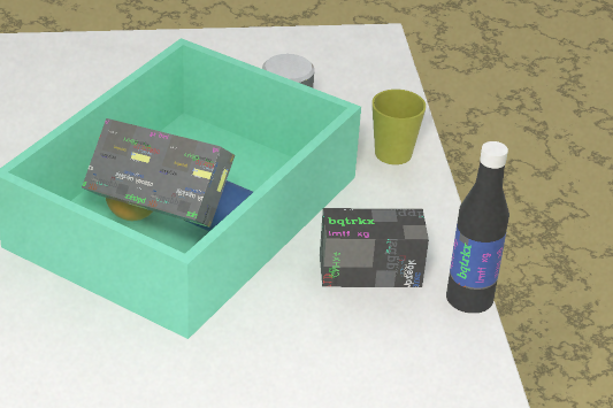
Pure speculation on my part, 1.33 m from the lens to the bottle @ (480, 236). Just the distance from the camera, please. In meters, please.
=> 1.64 m
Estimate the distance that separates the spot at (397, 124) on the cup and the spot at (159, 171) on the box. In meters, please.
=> 0.37 m
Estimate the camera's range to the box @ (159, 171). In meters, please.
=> 1.7 m
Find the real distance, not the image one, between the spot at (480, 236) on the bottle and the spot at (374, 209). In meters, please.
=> 0.16 m
